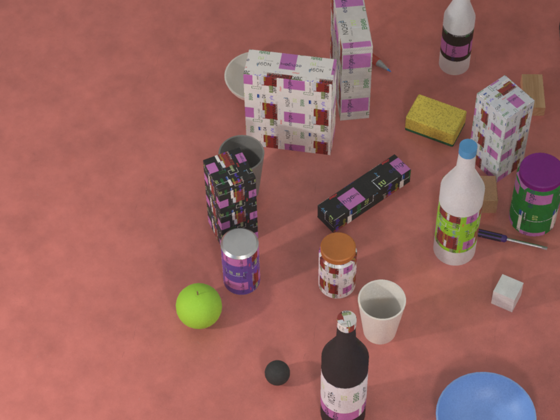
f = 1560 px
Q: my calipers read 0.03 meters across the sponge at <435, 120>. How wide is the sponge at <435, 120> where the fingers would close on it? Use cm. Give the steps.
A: True size ≈ 3.0 cm (from the question)
So the width is 3.0 cm.
